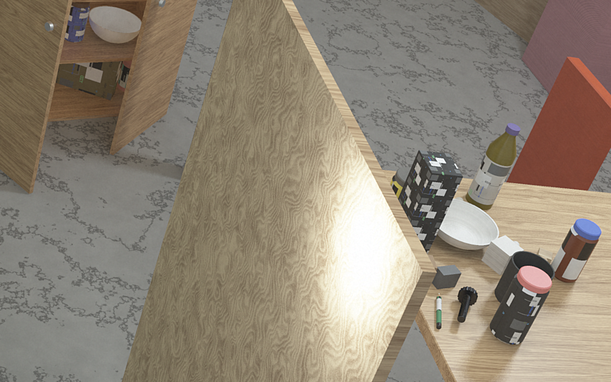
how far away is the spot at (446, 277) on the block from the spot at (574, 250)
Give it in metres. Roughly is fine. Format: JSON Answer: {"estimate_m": 0.3}
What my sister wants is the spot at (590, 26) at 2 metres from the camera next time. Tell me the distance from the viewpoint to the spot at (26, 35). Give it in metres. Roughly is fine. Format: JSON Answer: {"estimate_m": 3.1}
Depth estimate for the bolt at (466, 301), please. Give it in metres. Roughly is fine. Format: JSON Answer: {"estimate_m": 2.1}
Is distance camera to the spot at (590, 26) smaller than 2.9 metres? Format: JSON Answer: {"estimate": false}
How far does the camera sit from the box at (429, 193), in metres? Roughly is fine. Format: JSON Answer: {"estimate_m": 2.2}
